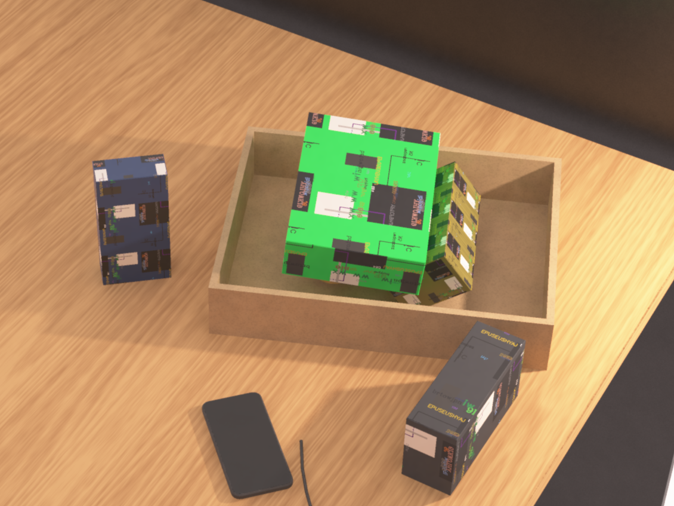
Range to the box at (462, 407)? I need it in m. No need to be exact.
It's roughly 2 m from the lens.
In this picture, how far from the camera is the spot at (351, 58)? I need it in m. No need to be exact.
It's 2.6 m away.
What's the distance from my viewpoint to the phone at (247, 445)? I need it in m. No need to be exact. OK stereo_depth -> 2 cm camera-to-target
About 2 m, going by the photo. Is 2 cm a typo?
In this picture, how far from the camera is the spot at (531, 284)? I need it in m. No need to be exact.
Approximately 2.3 m.
